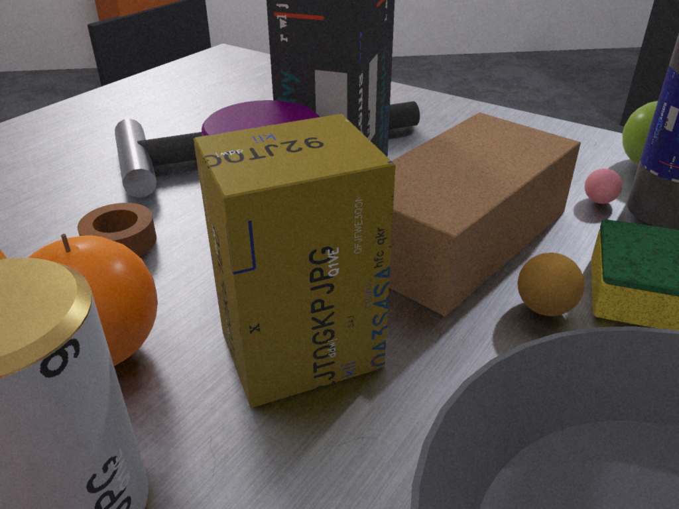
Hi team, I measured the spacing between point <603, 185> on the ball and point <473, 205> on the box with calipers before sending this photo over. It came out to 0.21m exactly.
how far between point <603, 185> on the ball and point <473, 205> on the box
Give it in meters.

The vector from point <603, 185> on the ball to point <473, 205> on the box has a length of 0.21m.

